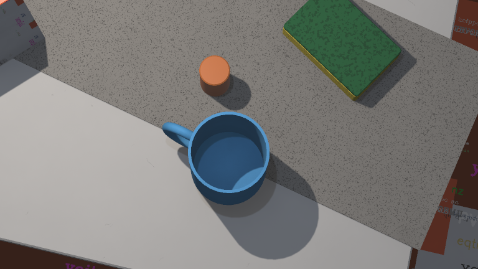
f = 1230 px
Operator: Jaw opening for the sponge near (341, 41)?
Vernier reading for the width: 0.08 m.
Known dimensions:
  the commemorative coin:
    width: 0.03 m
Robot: 0.08 m
